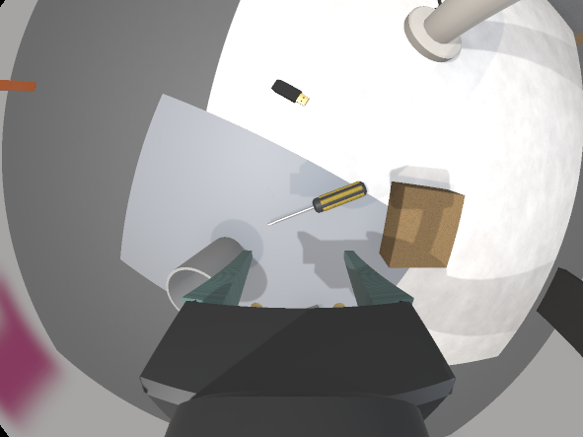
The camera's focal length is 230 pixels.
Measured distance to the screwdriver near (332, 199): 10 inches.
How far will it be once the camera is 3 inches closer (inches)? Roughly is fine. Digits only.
7
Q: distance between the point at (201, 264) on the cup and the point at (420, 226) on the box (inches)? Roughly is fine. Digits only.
9
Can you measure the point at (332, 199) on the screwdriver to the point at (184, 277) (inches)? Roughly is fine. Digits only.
8
